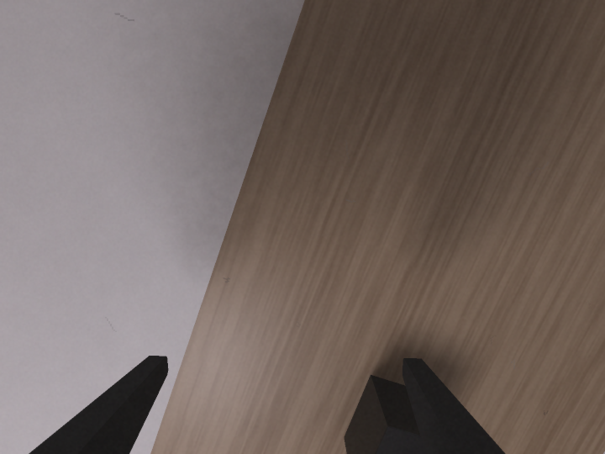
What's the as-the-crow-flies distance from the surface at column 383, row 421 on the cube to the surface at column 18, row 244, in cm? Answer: 17.6 cm
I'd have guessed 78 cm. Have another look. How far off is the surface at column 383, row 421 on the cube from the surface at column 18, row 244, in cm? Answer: 17.6 cm
